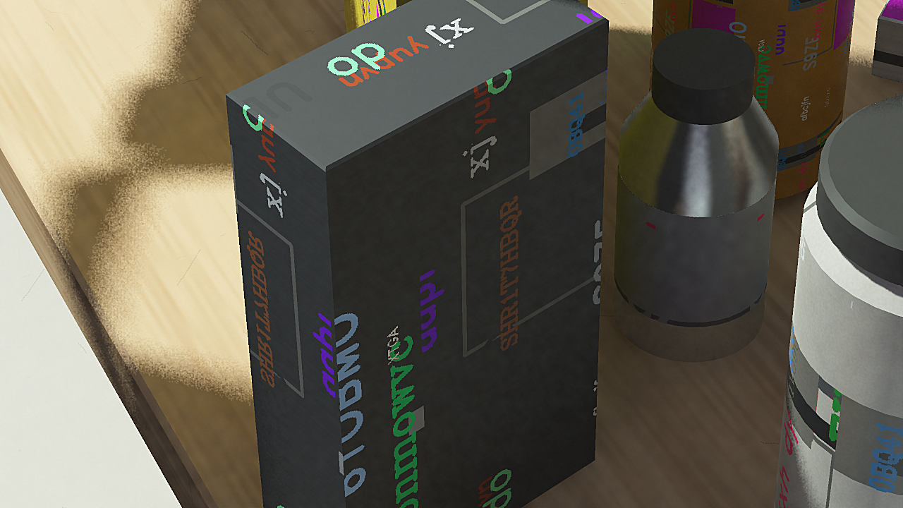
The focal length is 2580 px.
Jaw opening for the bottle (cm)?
4.7 cm.
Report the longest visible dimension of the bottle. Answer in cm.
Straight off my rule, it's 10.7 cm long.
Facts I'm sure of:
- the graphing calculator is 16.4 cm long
10.7 cm.
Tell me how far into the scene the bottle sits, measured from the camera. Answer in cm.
75.8 cm.
